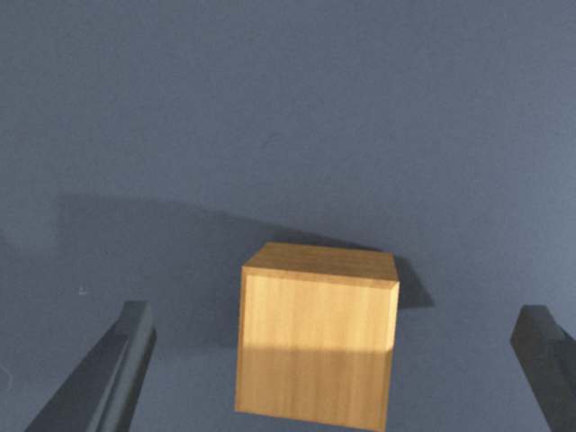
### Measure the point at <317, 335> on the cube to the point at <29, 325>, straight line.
3.9 in

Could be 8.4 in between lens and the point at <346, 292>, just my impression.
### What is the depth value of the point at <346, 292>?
4.2 in

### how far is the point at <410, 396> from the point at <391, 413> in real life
0.3 in

